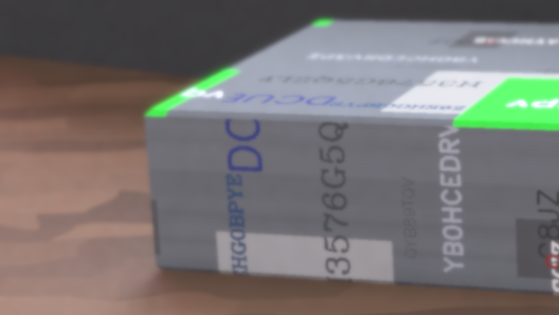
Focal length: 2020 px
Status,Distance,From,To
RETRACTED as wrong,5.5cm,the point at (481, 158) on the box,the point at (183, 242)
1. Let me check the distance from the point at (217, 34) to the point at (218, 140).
They're about 14.3cm apart.
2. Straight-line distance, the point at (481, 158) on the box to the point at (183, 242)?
I'd say 4.9cm.
